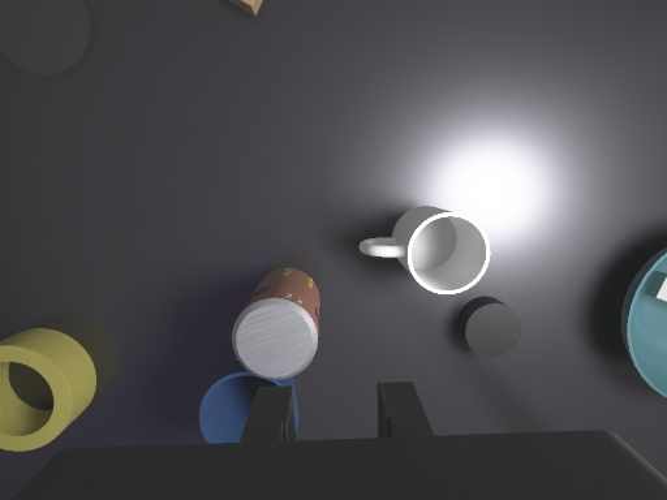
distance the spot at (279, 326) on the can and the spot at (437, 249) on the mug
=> 193mm.
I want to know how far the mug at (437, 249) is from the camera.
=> 446mm.
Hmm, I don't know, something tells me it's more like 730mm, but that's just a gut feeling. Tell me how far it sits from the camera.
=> 446mm.
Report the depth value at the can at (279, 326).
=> 334mm.
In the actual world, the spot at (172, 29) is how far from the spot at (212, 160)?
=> 125mm.
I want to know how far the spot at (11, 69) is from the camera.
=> 415mm.
